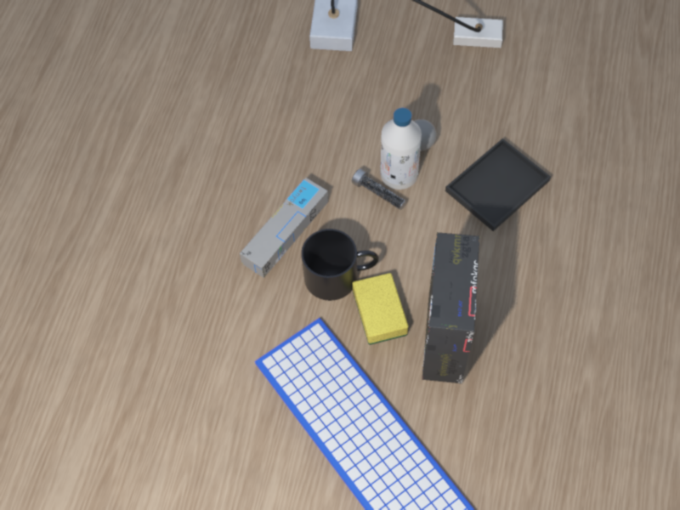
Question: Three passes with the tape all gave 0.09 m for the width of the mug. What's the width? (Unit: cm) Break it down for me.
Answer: Real size = 9.0 cm (from the question)
So the width is 9.0 cm.
